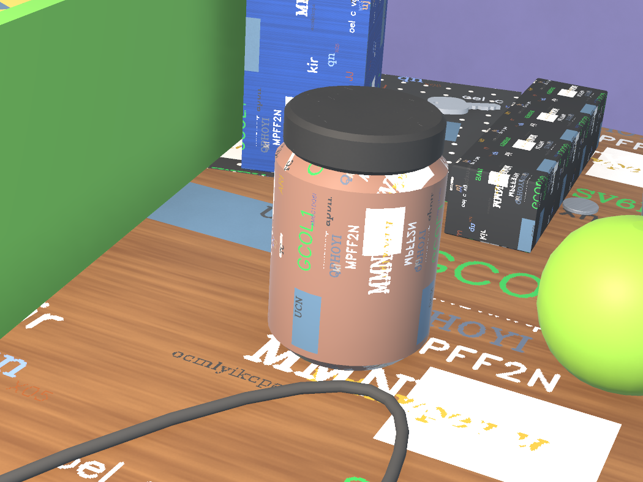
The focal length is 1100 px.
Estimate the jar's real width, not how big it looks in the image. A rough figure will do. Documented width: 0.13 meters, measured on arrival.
0.13 meters

